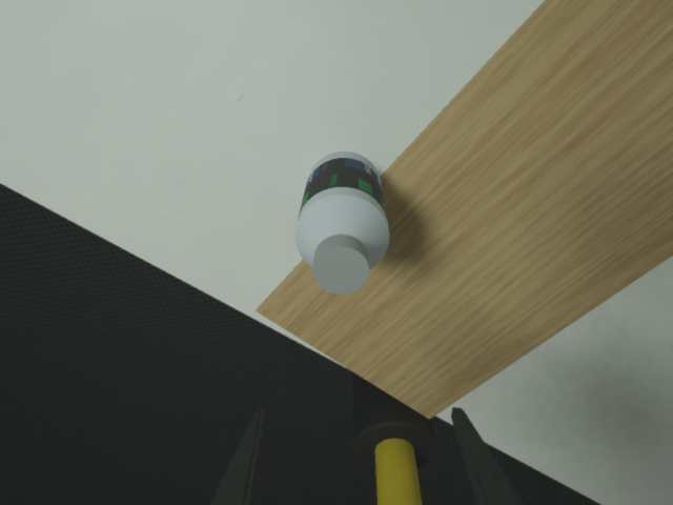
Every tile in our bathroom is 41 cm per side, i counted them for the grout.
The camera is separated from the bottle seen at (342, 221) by 23.1 cm.
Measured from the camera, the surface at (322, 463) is 167 cm away.
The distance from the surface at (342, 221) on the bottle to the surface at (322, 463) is 167.2 cm.
